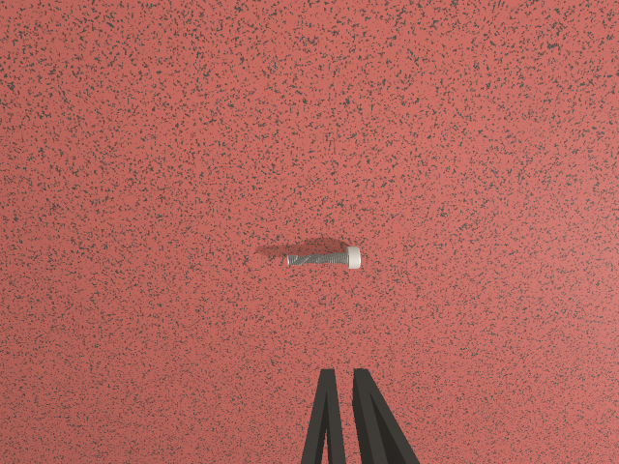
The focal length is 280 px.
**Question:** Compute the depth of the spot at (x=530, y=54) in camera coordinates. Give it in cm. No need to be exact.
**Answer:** 17 centimetres.

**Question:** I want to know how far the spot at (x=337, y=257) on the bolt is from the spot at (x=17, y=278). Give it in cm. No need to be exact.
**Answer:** 23 centimetres.

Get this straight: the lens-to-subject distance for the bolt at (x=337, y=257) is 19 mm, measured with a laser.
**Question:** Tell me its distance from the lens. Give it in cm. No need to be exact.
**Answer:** I think there's been a mix-up: it looks like 19 centimetres, not 19 mm.

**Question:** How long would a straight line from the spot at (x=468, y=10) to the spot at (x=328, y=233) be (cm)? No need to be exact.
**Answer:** 15 centimetres.

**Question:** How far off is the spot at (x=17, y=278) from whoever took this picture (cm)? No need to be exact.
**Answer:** 20 centimetres.

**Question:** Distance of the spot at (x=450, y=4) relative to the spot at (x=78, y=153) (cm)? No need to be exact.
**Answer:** 24 centimetres.

